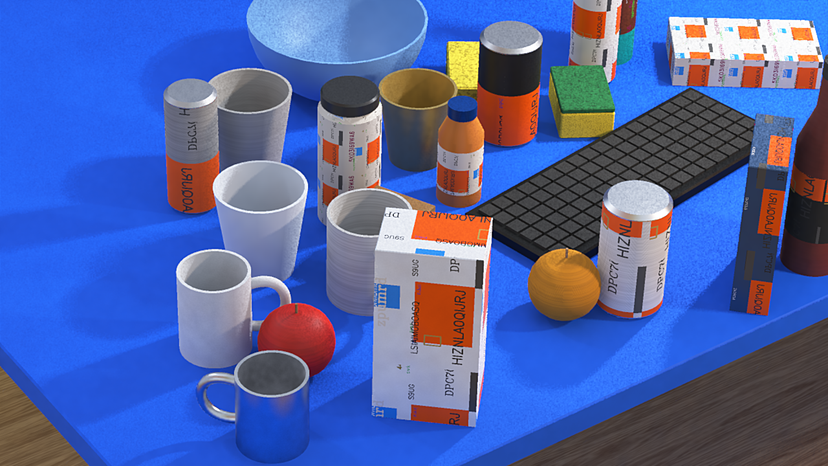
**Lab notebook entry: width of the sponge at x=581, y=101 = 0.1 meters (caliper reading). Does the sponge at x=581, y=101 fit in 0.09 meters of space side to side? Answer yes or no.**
No.

